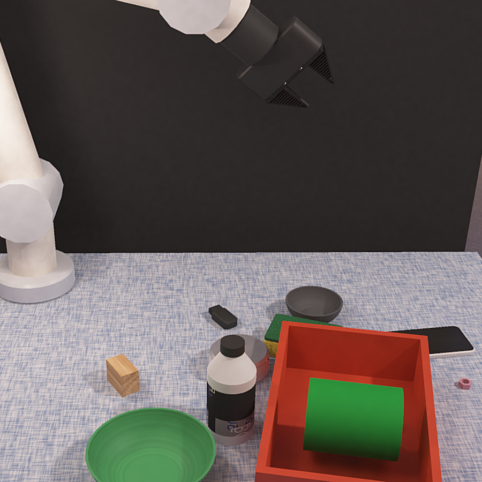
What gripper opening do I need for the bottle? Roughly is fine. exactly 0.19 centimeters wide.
About 6 centimeters, going by the photo. Is 0.19 centimeters a typo?

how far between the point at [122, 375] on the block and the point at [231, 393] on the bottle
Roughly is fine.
roughly 18 centimeters

